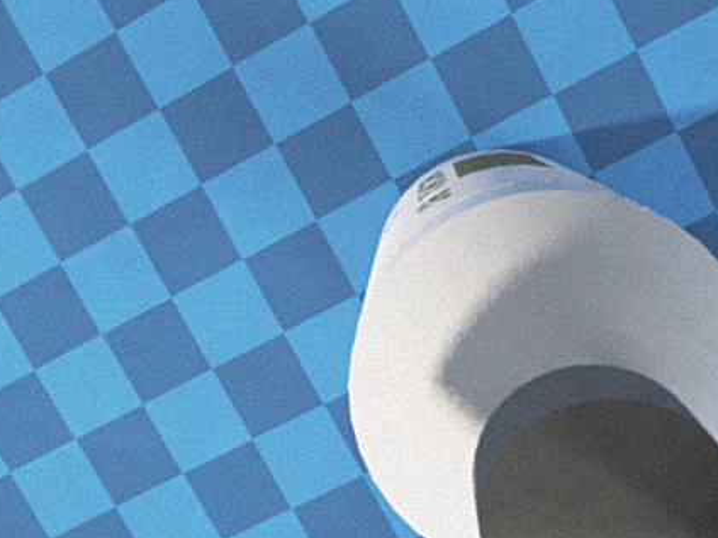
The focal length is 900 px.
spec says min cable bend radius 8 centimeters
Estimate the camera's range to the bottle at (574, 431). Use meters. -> 0.102 metres
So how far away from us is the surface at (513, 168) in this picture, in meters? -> 0.184 metres
